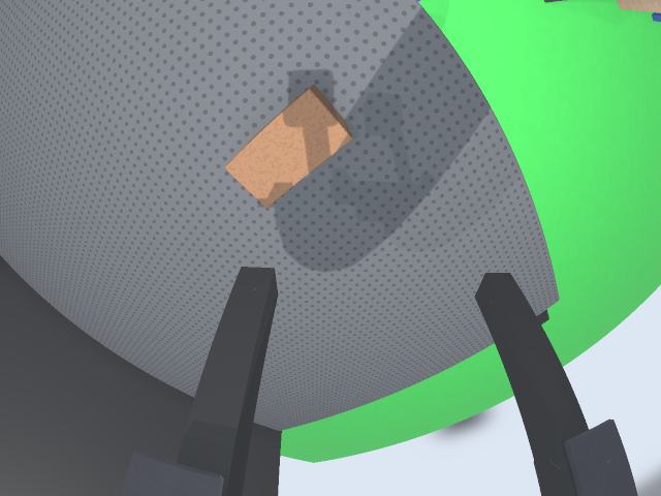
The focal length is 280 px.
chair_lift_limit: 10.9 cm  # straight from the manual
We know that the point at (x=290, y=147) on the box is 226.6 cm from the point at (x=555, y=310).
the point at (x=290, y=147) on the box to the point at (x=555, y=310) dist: 226.6 cm
